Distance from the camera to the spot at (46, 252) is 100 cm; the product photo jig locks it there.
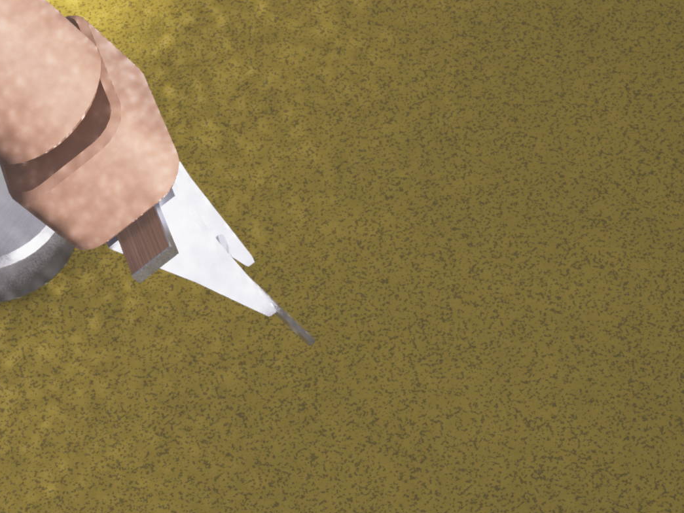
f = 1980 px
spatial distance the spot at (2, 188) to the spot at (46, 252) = 4.6 cm
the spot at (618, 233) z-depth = 99.4 cm
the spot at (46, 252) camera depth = 100 cm
